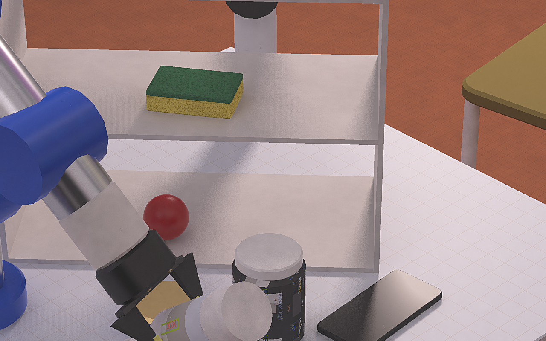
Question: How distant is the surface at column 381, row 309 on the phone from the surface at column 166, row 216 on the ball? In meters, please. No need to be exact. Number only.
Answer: 0.3

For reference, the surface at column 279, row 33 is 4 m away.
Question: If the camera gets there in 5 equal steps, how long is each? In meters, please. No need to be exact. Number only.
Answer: 0.8

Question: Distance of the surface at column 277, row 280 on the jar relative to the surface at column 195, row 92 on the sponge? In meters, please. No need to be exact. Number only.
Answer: 0.3

